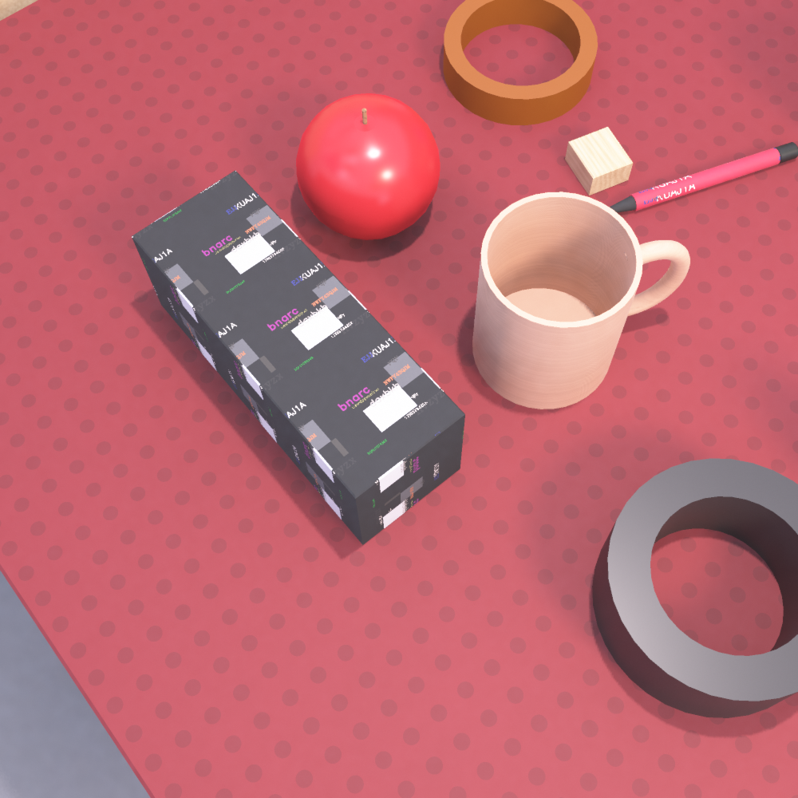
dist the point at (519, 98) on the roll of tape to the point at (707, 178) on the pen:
0.124 meters
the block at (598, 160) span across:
0.031 meters
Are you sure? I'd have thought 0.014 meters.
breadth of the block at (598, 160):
0.031 meters
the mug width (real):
0.087 meters
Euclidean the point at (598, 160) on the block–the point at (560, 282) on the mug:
0.087 meters
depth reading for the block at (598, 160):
0.621 meters
